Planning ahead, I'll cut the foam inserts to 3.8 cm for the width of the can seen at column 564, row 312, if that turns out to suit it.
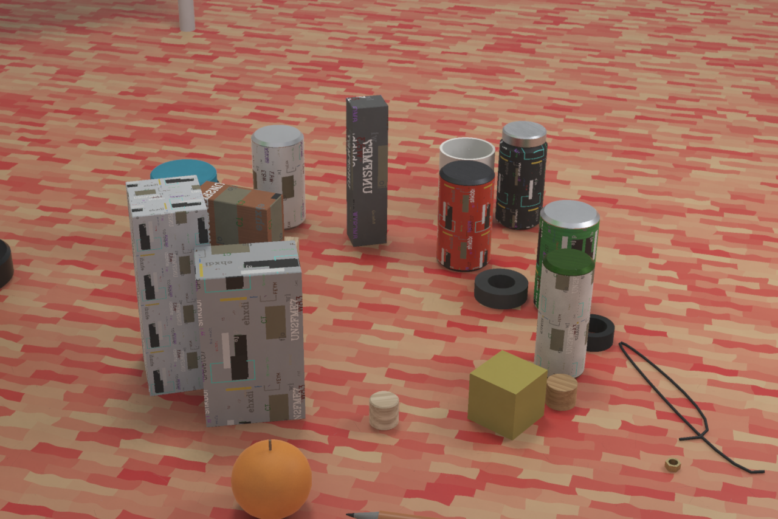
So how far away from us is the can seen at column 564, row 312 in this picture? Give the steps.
Physical span ≈ 5.2 cm
Edge pixels: (538, 311), (589, 316)
Span in pixels = √((589 - 538)² + (316 - 311)²) = 51 px
Focal length ≈ 1230 px
Distance from the camera = focal length · physical span / span in pixels = 1230 · 5.2 / 51 = 125.4 cm
